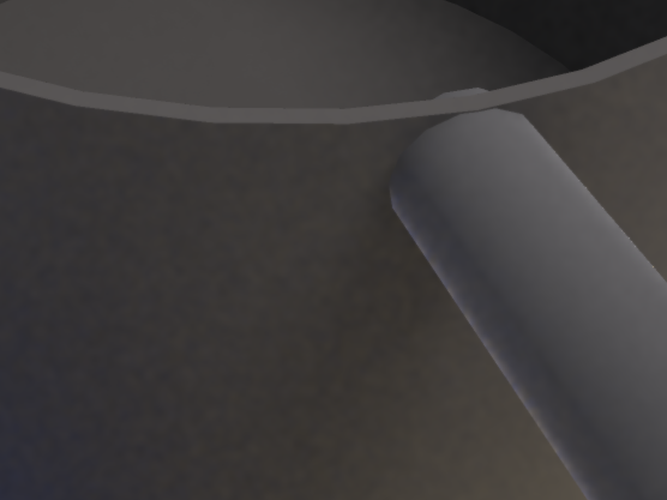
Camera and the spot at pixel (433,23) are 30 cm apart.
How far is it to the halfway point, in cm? Going by the figure you gave, it's 15 cm.
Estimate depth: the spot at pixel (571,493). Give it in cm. 22.3 cm from the camera.
